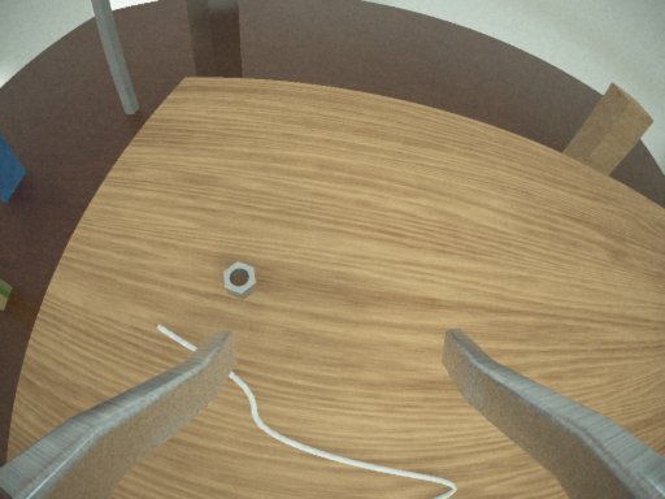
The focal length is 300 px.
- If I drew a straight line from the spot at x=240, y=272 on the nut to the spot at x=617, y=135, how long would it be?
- ~174.2 centimeters
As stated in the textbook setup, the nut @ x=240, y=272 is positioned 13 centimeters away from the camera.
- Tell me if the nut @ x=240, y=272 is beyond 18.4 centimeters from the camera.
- No
